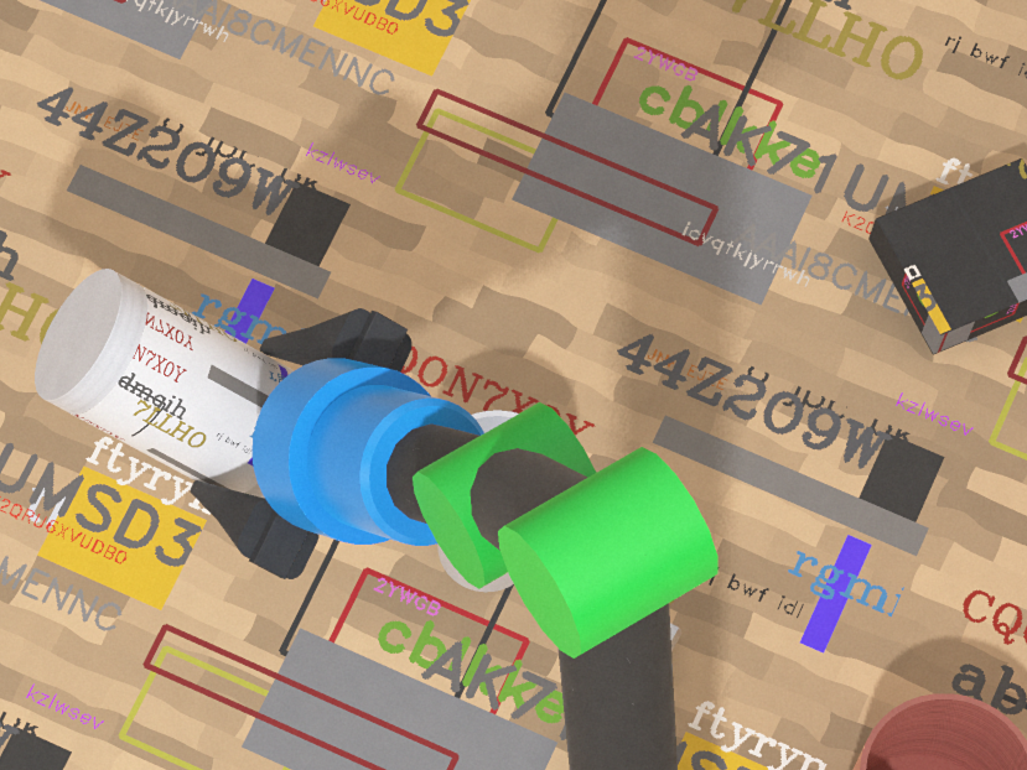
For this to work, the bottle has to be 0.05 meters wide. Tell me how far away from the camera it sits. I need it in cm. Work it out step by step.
Physical size ~ 6.7 cm
Edges: (136, 449), (204, 321)
Size in the image = sqrt((204 - 136)**2 + (449 - 321)**2) = 145 px
Focal length ~ 4270 px
Depth = focal length * physical size / size in the image = 4270 * 6.7 / 145 = 197.3 cm
